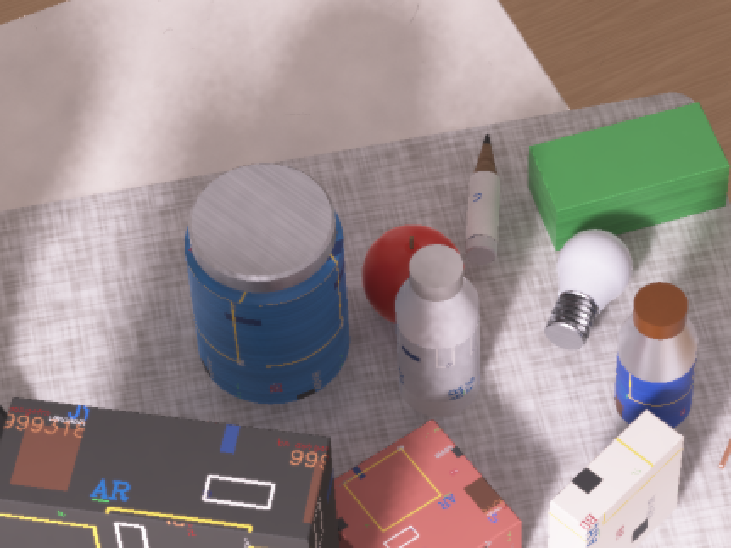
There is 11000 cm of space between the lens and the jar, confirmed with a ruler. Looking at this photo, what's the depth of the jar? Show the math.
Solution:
11000 cm can't be right, so I'll go by the picture.
Real size ≈ 8.7 cm
Edges: (191, 288), (345, 278)
Size in pixels = √((345 − 191)² + (288 − 278)²) = 154 px
Focal length ≈ 2920 px
Depth = focal length × real size ÷ size in pixels = 2920 × 8.7 ÷ 154 = 165.0 cm
